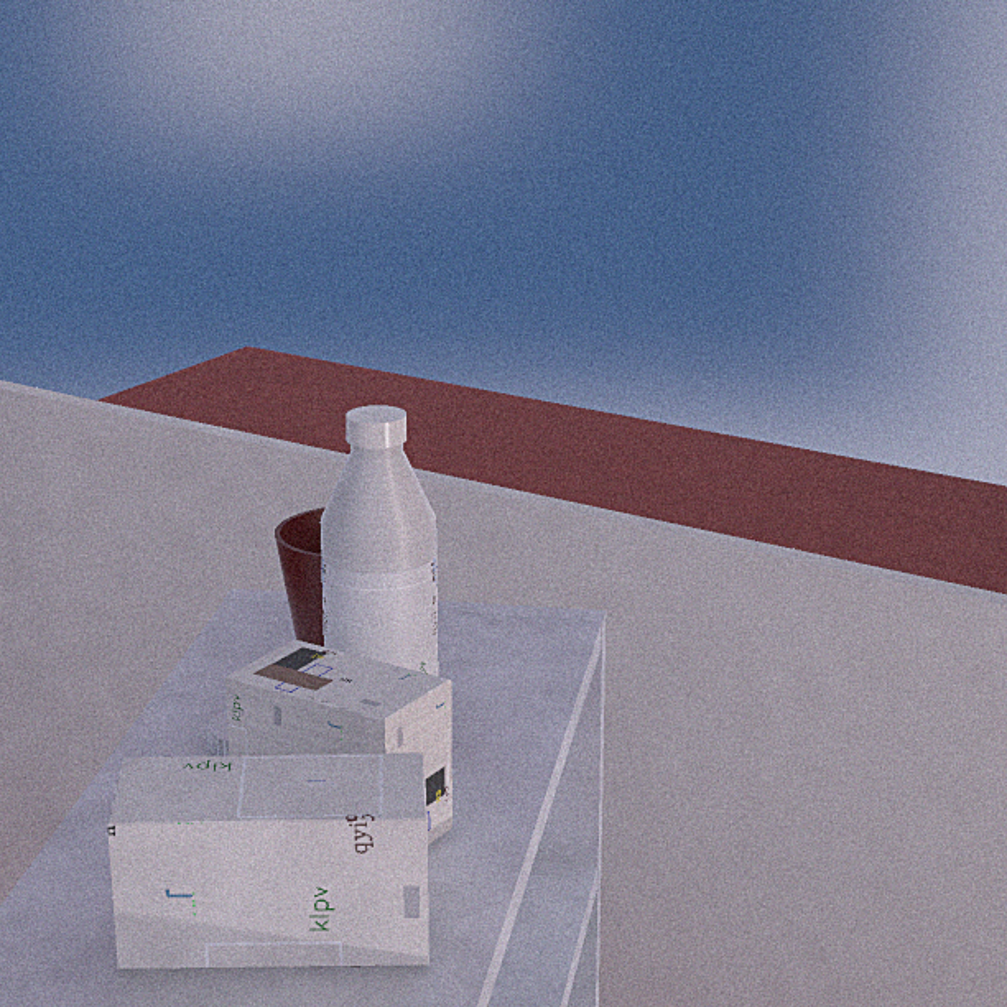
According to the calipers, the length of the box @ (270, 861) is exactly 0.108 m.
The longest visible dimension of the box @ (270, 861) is 0.108 m.
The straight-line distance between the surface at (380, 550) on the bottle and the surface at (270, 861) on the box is 0.17 m.
